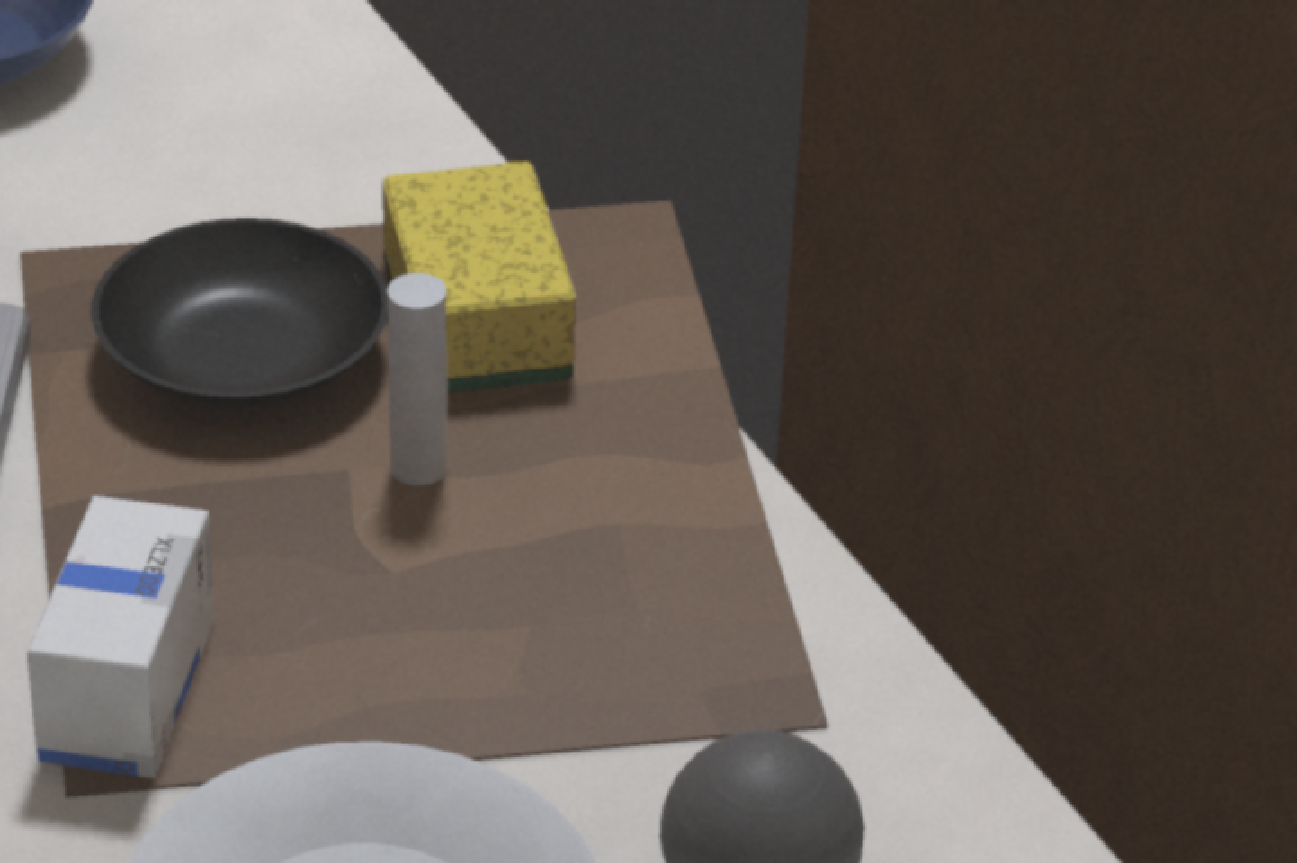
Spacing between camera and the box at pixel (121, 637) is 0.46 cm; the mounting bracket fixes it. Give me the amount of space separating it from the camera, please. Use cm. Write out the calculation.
0.46 cm can't be right, so I'll go by the picture.
Actual span: about 9.8 cm
Edges: (72, 764), (168, 506)
Apparent span = sqrt((168 - 72)^2 + (764 - 506)^2) = 275 px
Focal length: about 3890 px
Depth = focal length * actual span / apparent span = 3890 * 9.8 / 275 = 138.6 cm
